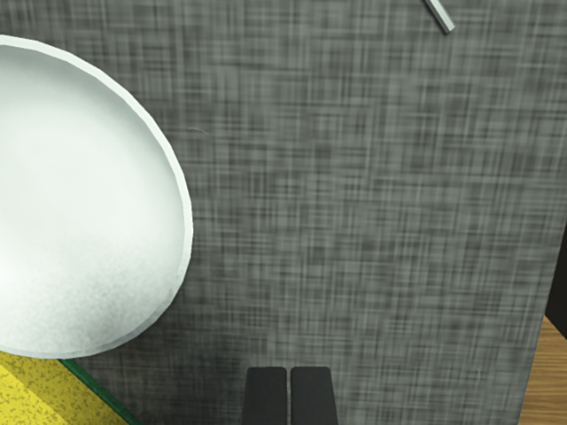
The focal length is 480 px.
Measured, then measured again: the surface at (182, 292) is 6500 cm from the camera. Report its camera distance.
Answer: About 22 cm, going by the photo. Is 6500 cm a typo?
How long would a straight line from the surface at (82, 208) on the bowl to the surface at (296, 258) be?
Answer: Roughly 10 cm.
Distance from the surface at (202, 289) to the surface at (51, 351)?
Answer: I'd say 7 cm.
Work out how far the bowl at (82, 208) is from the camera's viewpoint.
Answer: Roughly 21 cm from the viewpoint.
